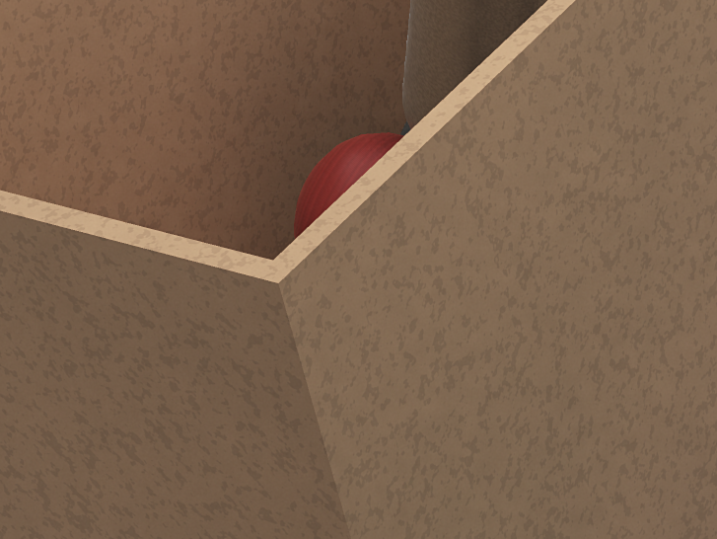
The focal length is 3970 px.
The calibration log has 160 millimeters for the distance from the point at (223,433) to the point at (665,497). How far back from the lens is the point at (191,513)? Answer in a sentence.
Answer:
Relative to the camera, the point at (191,513) sits at a depth of 1017 millimeters.
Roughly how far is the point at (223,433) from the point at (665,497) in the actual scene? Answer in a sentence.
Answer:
Taking depth into account, the point at (223,433) and the point at (665,497) are 160 millimeters apart.
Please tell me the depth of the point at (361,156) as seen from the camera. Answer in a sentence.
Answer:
Measured from the camera, the point at (361,156) is 1132 millimeters away.
